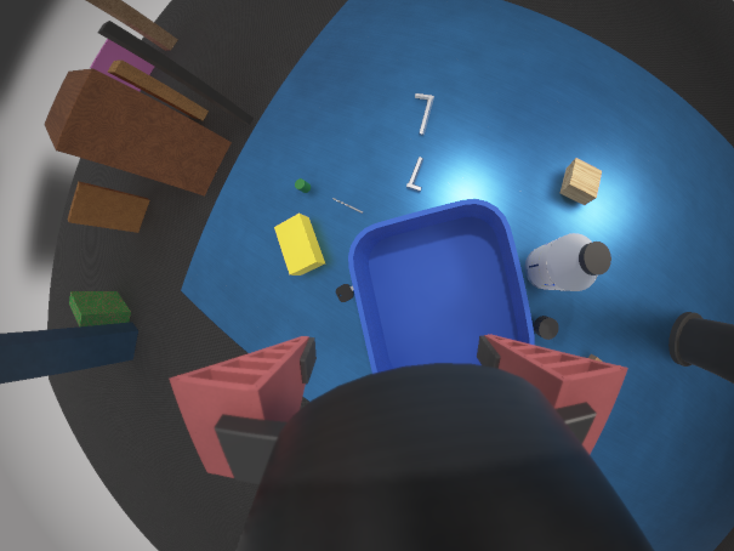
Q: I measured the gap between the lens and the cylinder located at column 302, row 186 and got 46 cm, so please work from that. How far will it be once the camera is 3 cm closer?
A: 43 cm
